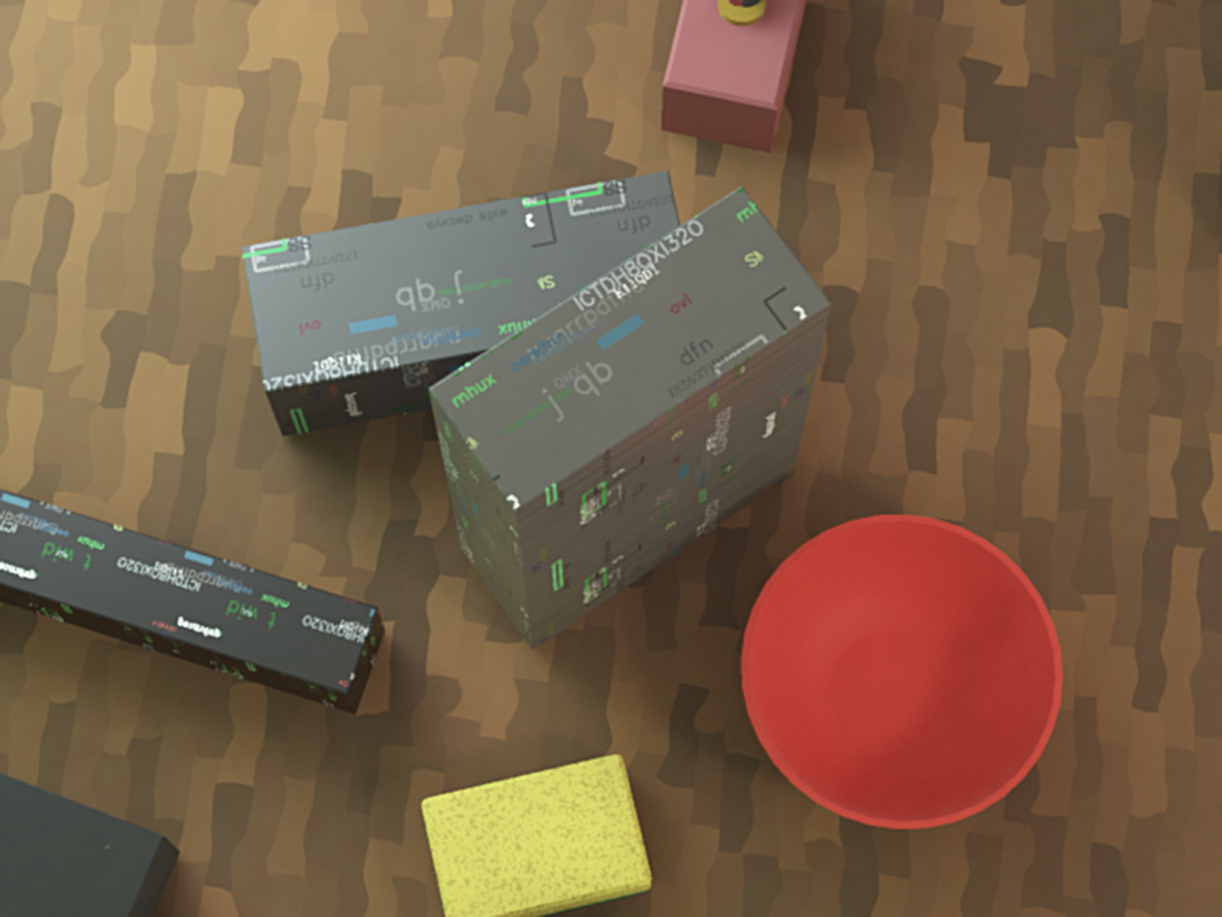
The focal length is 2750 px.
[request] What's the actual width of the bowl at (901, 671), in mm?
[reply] 136
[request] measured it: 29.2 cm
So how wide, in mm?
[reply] 292
